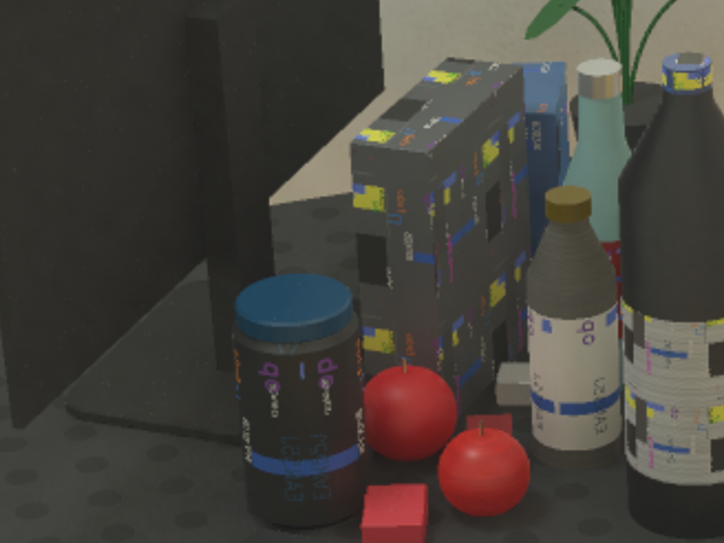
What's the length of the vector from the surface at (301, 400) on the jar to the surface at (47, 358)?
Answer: 0.5 feet.
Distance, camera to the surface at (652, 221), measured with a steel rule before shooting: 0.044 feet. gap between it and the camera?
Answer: I think there's been a mix-up: it looks like 6.7 feet, not 0.044 feet.
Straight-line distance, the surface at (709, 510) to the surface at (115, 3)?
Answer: 1.7 feet.
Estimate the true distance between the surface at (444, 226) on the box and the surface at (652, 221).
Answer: 0.7 feet.
